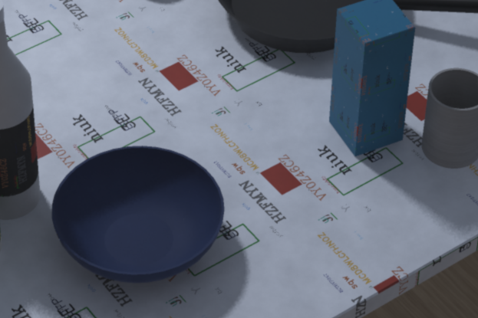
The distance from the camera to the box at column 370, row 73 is 2.14 m.
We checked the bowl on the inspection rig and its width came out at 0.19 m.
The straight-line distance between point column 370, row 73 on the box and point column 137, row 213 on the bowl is 0.31 m.
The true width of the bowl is 0.19 m.
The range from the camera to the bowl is 2.1 m.
